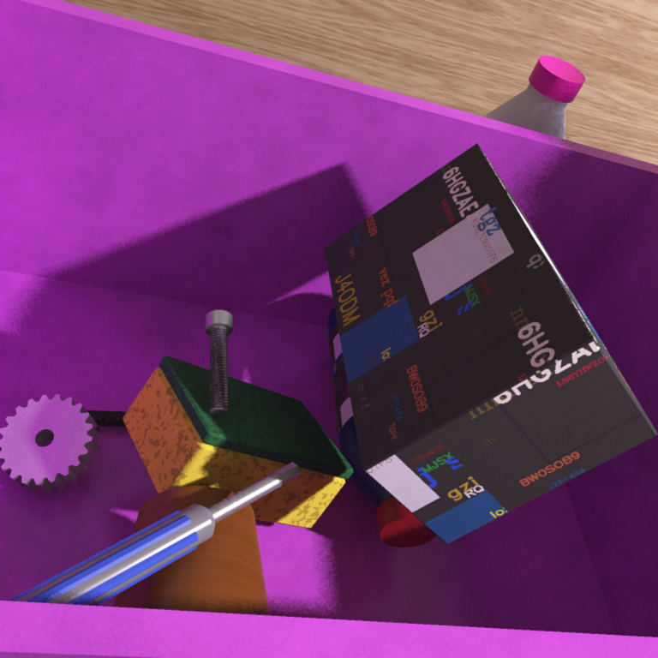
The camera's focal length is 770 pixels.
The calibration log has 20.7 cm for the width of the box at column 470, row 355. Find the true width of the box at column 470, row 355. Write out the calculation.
Real span = 20.7 cm (as stated)
Answer: 20.7 cm
